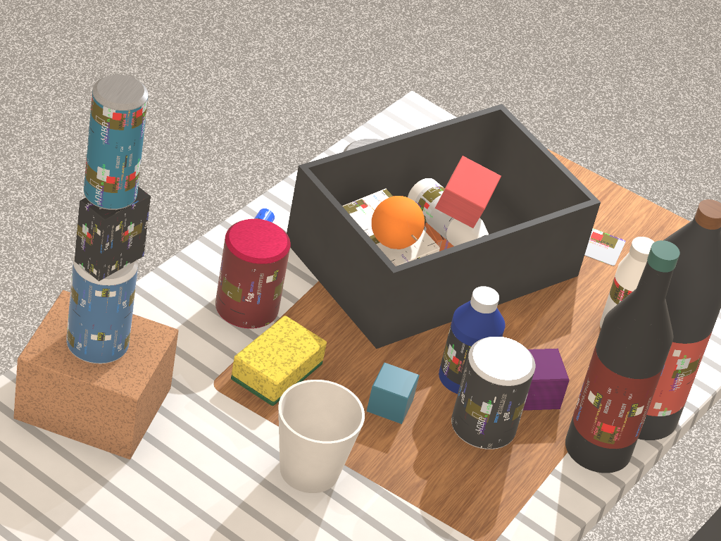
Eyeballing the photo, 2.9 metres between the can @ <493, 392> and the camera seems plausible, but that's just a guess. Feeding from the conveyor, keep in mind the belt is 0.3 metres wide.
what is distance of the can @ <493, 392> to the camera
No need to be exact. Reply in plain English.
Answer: Seen from the camera, the can @ <493, 392> lies at a depth of 2.3 metres.
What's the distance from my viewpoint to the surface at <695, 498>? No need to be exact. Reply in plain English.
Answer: The distance between the lens and the surface at <695, 498> is 3.6 metres.
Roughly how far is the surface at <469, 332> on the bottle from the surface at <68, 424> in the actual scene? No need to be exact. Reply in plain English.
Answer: The distance from the surface at <469, 332> on the bottle to the surface at <68, 424> is 0.5 metres.
